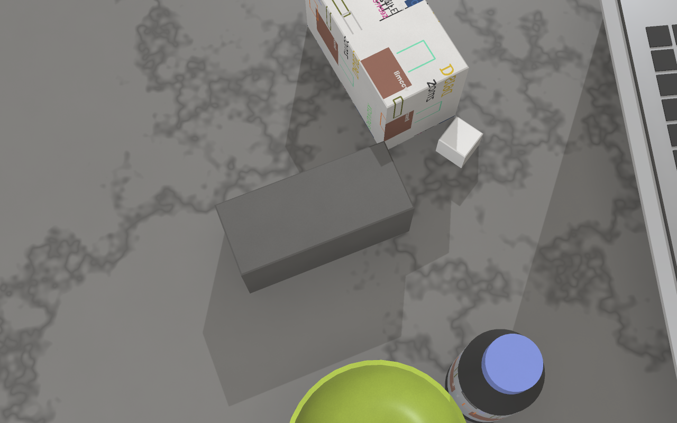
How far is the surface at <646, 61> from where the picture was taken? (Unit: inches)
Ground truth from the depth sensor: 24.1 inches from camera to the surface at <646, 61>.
24.1 inches
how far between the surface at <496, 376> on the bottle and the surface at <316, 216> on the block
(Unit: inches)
6.1 inches
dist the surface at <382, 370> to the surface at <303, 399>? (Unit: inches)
2.1 inches
